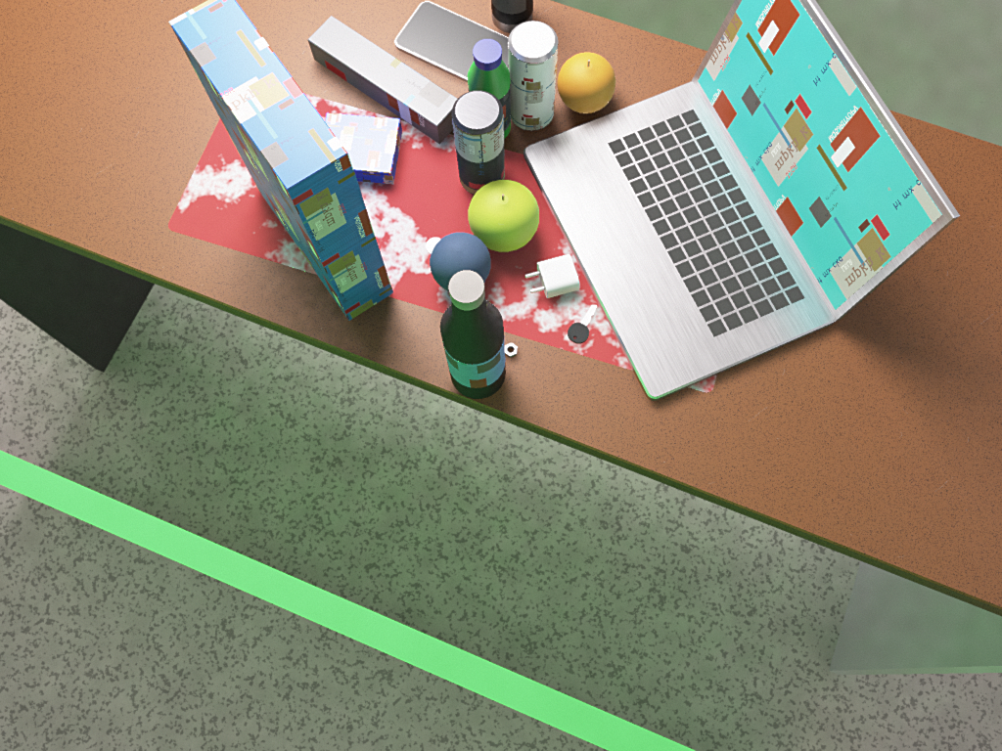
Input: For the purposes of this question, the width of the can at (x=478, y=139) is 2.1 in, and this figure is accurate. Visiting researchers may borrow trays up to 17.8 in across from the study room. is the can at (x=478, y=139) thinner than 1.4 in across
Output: no
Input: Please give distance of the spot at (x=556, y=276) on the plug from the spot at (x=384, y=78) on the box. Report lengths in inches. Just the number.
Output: 12.8
